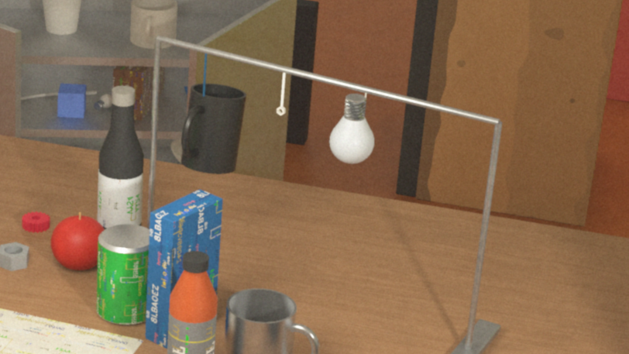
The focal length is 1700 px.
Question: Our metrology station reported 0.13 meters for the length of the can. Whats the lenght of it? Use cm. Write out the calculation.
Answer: Real span = 13.0 cm (from the question)
No estimate is needed, so the answer is 13.0 cm.
